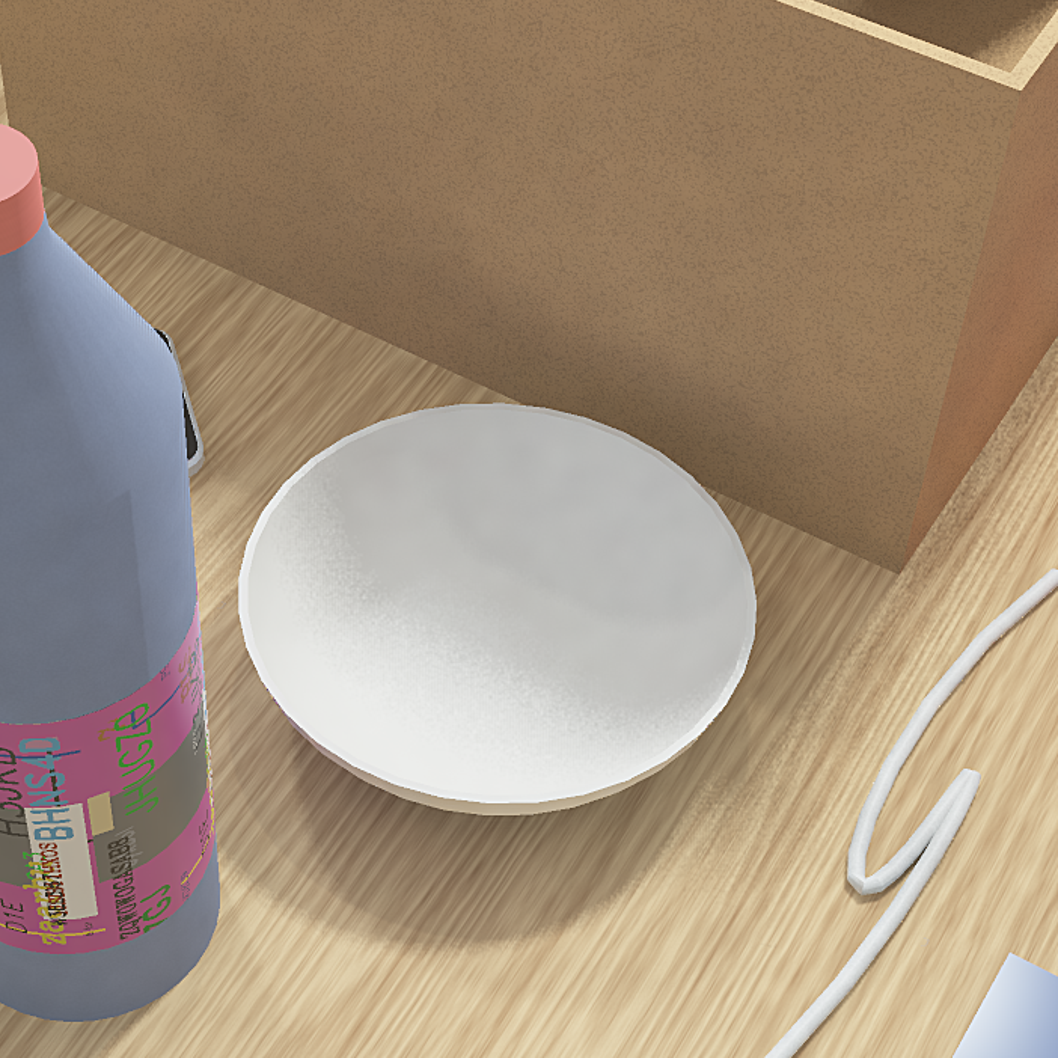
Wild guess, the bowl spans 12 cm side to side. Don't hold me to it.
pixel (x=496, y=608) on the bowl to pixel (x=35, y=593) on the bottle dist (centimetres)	29.1
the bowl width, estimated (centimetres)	17.1
